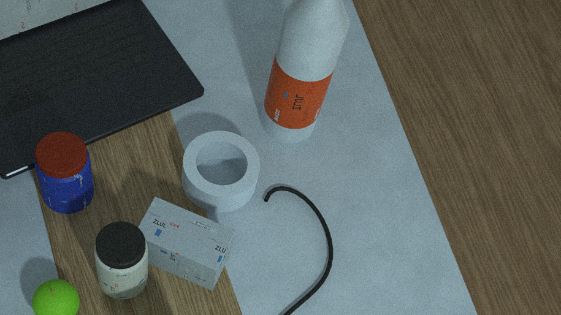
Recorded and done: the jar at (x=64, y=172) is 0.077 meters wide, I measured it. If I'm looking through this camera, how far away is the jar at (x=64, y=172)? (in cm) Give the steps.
Physical span = 7.7 cm, as given
Endpoints: (37, 176), (90, 168)
Span in the image = √((90 - 37)² + (176 - 168)²) = 54 px
Focal length ≈ 740 px
Distance = focal length × physical span / span in the image = 740 × 7.7 / 54 = 105.5 cm
